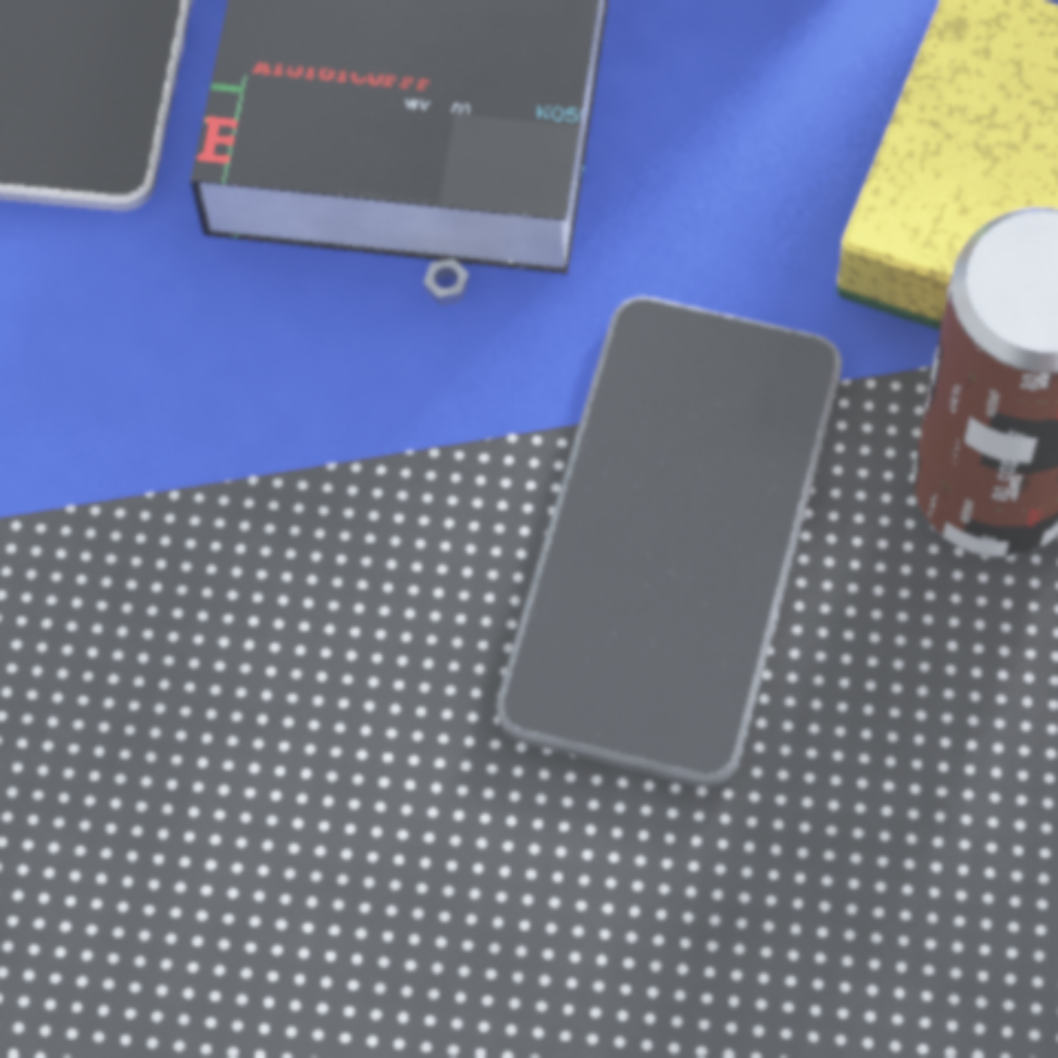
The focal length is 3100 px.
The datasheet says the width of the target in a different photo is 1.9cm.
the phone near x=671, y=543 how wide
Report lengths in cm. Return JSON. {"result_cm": 7.5}
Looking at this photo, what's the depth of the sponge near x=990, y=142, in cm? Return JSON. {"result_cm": 100.5}
